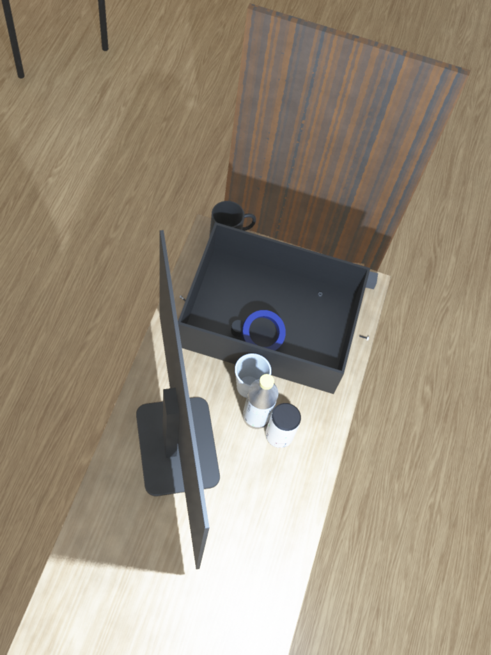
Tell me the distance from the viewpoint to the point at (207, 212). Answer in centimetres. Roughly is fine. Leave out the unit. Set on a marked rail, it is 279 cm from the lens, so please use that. 279
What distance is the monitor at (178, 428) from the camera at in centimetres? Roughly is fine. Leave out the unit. 149
